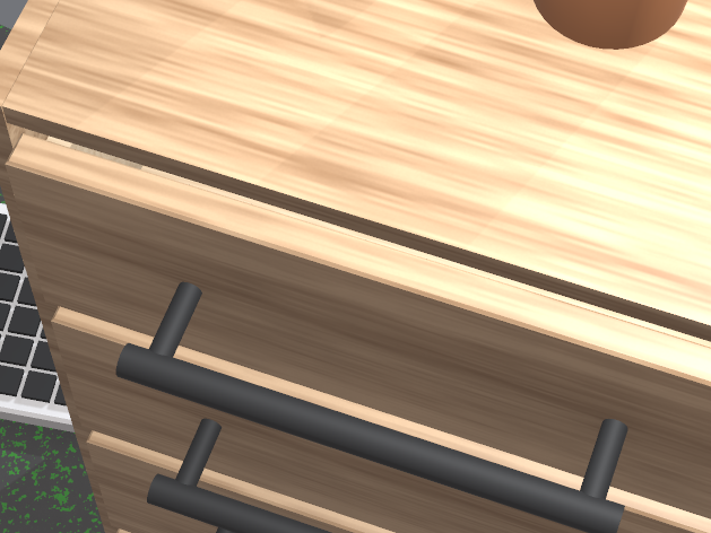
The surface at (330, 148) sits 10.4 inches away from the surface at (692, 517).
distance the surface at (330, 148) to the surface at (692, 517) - 10.4 inches
